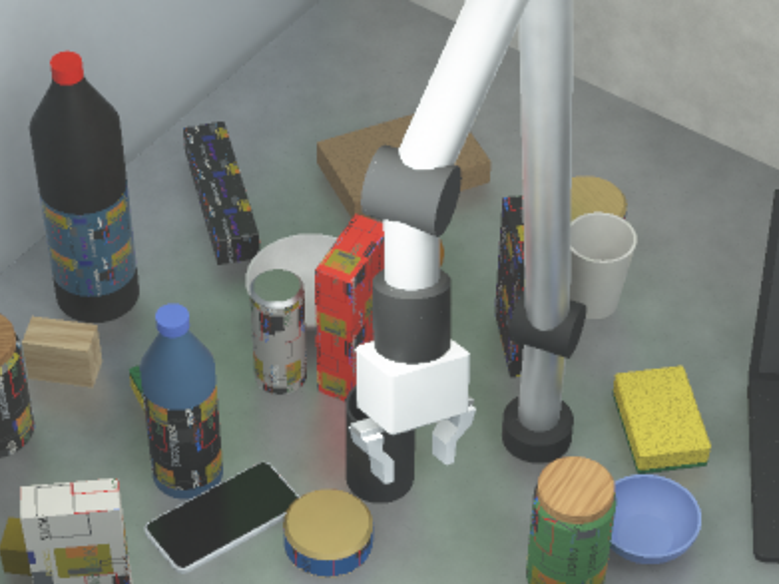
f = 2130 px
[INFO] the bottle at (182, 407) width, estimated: 0.07 metres
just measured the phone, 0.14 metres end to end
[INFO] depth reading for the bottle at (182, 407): 1.94 metres
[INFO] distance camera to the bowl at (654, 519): 2.02 metres
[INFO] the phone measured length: 0.14 metres
